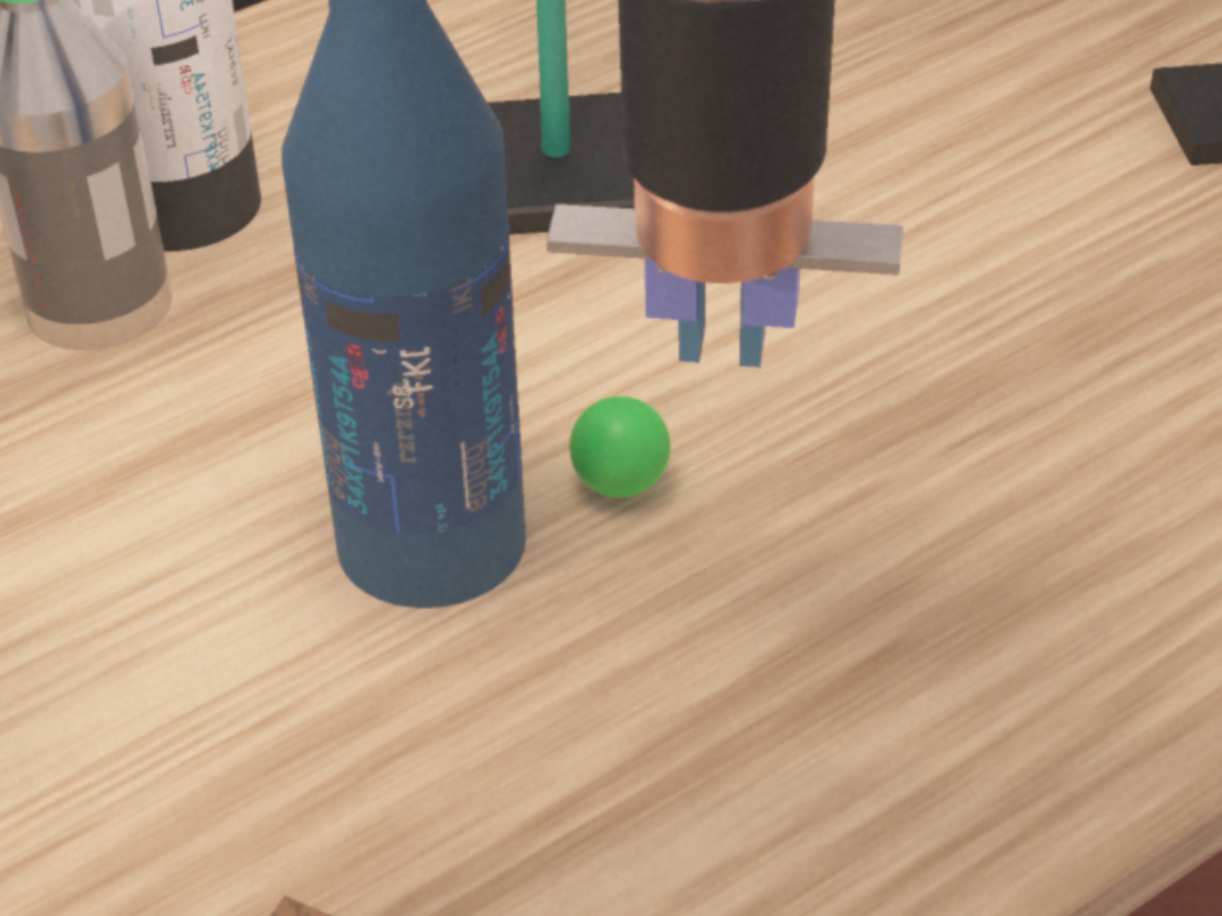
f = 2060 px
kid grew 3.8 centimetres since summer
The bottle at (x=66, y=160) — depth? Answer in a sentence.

I'd say 86.9 centimetres.

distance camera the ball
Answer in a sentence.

I'd estimate 80.7 centimetres.

